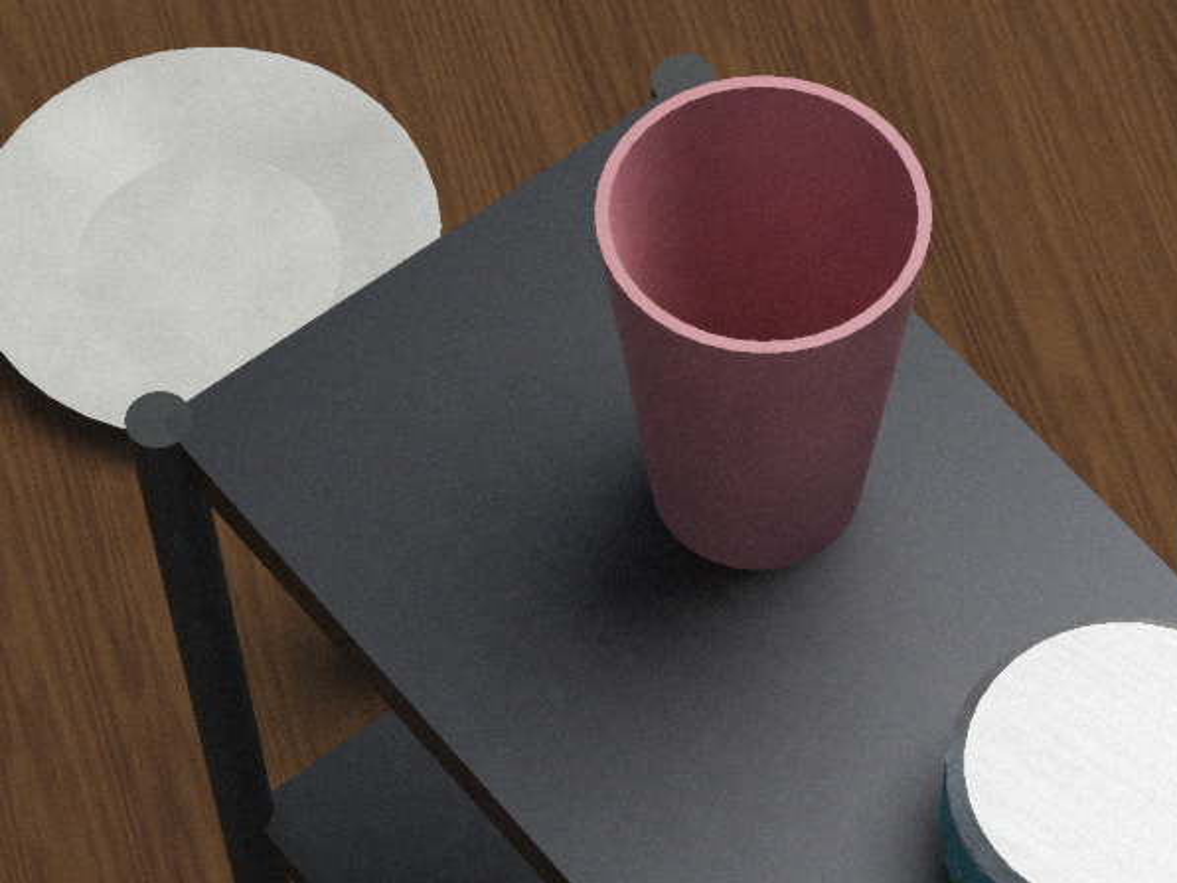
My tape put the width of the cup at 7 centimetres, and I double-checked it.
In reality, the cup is 7 centimetres wide.
